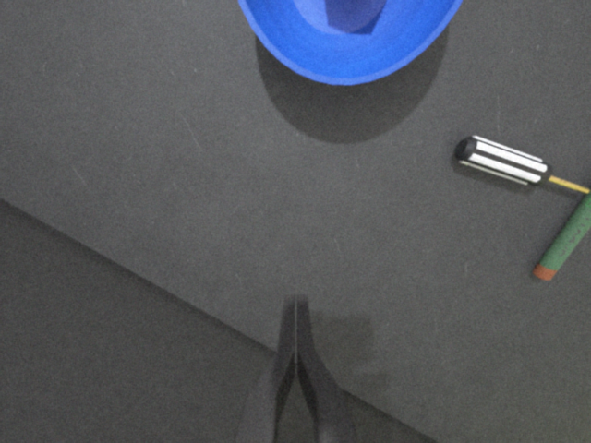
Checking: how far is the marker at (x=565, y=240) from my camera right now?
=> 22 cm
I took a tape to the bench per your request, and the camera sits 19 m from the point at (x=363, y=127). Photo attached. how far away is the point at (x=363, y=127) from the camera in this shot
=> That 19 m doesn't fit this picture. I'd estimate 19 cm.
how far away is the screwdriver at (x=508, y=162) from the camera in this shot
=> 18 cm
